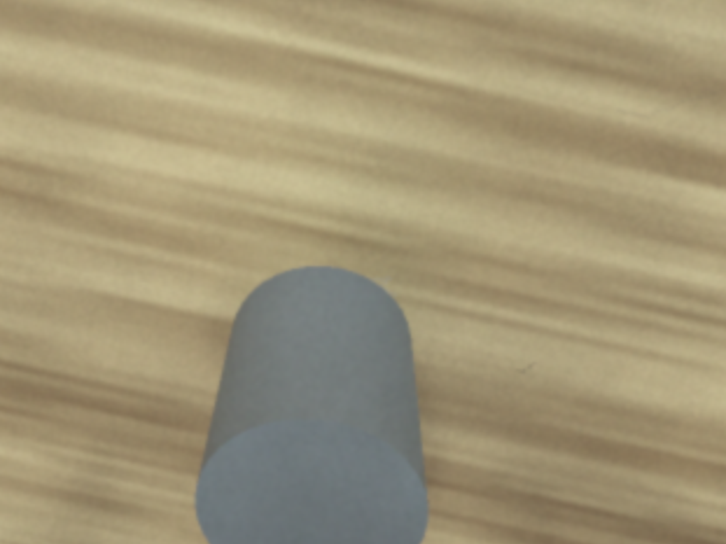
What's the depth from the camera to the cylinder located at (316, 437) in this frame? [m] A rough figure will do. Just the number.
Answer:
0.13
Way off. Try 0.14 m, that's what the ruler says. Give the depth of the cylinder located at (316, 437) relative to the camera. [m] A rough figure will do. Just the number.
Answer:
0.14
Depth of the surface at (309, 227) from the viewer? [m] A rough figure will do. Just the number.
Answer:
0.18
